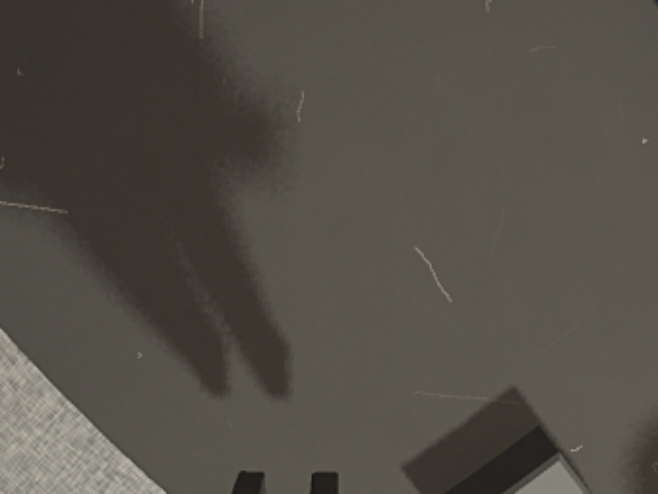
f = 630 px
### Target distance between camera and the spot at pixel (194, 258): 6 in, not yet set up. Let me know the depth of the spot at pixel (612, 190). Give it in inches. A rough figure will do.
6 in

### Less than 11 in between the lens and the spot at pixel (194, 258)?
Yep

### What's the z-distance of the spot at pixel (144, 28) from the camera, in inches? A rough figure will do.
6 in

